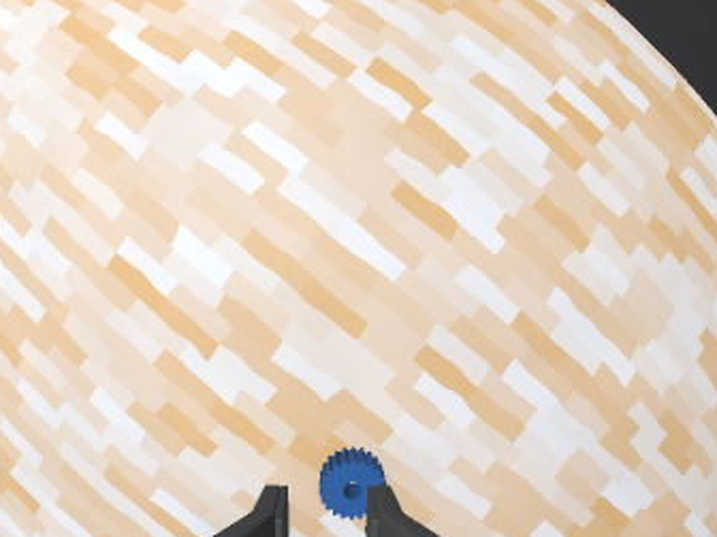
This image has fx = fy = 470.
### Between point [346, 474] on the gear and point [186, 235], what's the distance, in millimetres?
About 131 mm.

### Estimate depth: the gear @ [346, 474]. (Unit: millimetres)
Roughly 191 mm.

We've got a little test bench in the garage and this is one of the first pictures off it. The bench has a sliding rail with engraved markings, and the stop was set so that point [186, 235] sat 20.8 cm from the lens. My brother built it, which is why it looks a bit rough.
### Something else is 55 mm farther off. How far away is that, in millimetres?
It works out to 263 mm.

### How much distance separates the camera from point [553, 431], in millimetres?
Depth: 212 mm.

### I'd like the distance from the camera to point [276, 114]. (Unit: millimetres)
211 mm.

